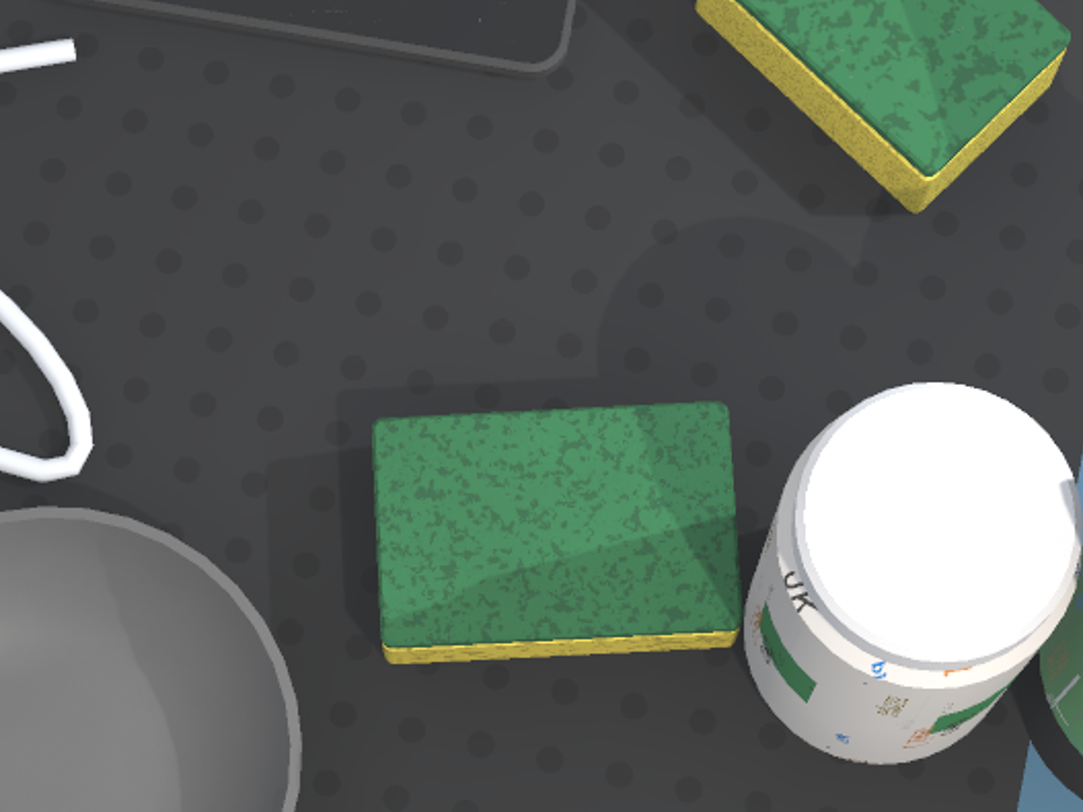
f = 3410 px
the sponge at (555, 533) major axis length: 95 millimeters
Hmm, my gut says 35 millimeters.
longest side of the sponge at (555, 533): 95 millimeters
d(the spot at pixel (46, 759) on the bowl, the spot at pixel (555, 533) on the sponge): 149 millimeters
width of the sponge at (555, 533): 65 millimeters
